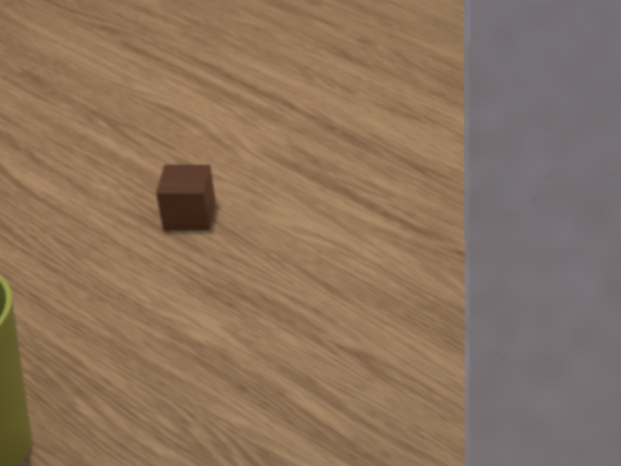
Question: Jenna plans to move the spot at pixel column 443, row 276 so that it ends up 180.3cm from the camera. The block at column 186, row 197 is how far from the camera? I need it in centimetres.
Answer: I'd say 95.9cm.

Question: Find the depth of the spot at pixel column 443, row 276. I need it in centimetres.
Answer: 91.8cm, roughly.

